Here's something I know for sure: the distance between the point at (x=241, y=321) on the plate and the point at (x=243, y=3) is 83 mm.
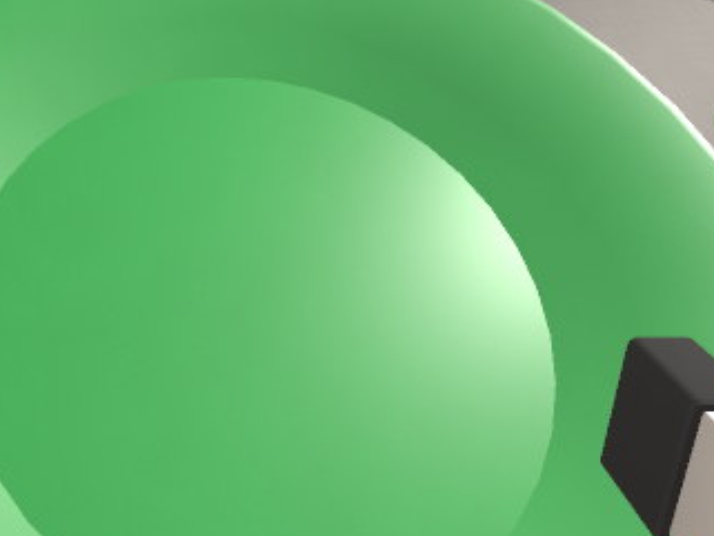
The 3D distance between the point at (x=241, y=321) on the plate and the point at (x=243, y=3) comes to 83 mm.
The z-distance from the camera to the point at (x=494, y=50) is 194 mm.
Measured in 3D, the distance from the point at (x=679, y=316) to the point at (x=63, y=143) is 131 mm.
